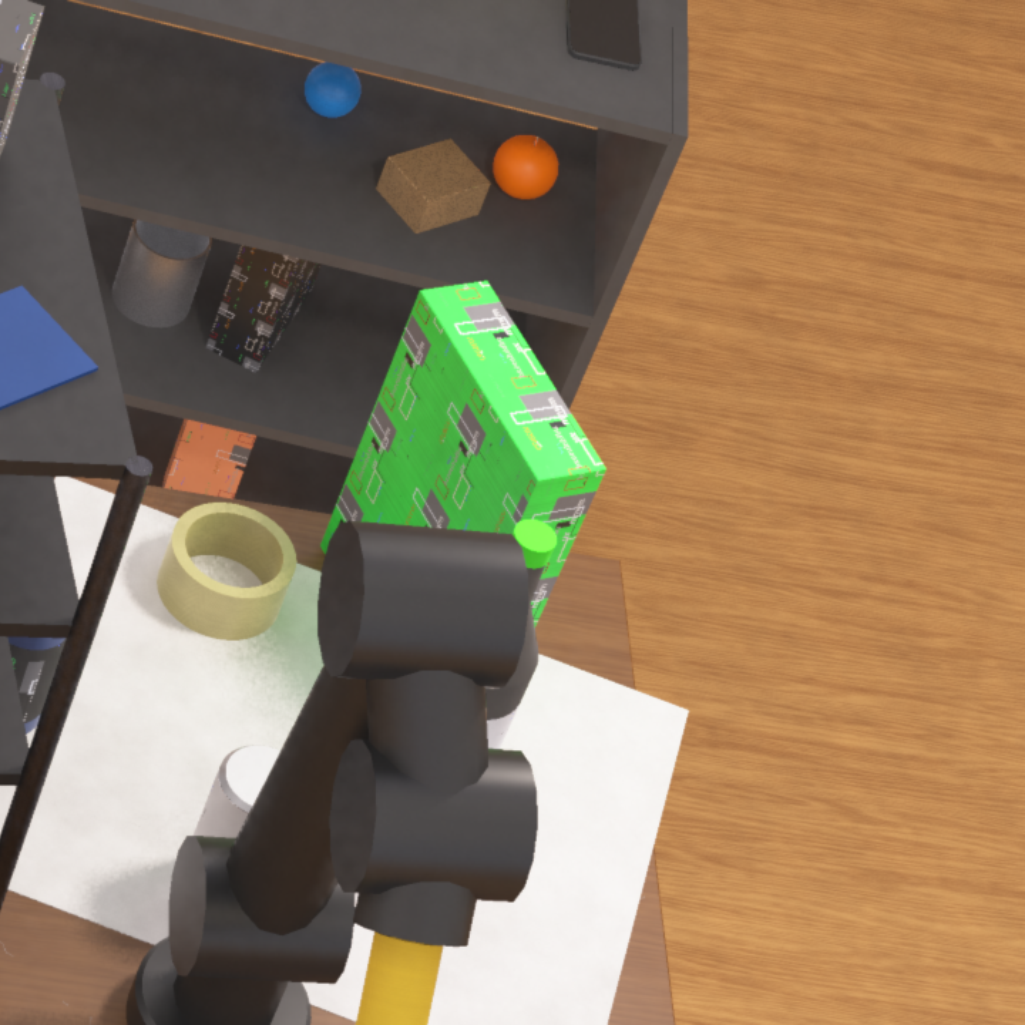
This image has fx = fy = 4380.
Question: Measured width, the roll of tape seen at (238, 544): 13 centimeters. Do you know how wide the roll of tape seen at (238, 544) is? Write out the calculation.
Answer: Real size = 13.0 cm (your figure)
No estimate is needed, so the answer is 13.0 cm.
